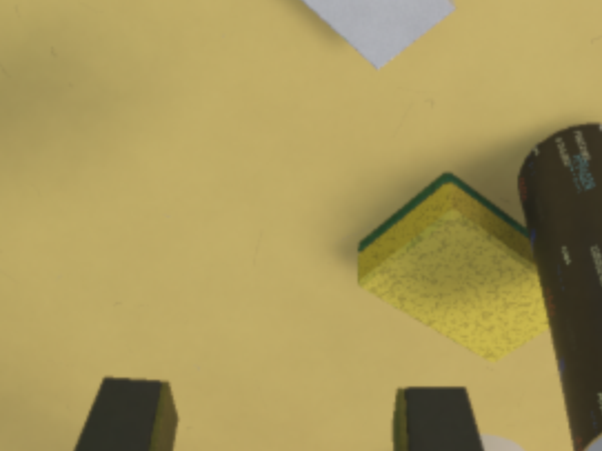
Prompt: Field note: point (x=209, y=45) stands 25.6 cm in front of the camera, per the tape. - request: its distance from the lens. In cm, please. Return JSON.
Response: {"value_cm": 25.6}

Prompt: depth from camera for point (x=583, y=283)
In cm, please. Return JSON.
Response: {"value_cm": 21.6}

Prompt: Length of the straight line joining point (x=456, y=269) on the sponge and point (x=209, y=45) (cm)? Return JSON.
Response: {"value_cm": 12.9}

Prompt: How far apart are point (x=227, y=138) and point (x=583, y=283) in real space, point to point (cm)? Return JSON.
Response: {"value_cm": 14.4}

